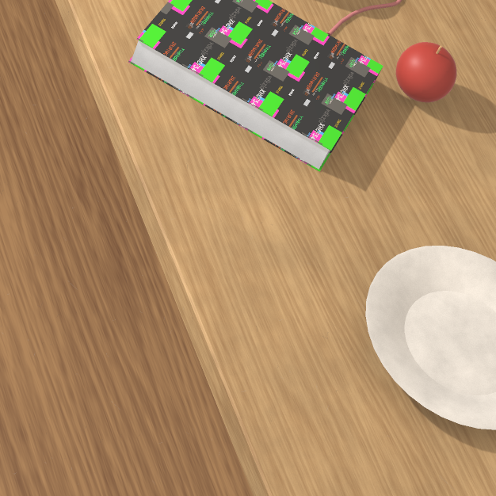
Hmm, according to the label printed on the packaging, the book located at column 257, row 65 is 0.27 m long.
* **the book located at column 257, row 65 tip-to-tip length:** 0.27 m.
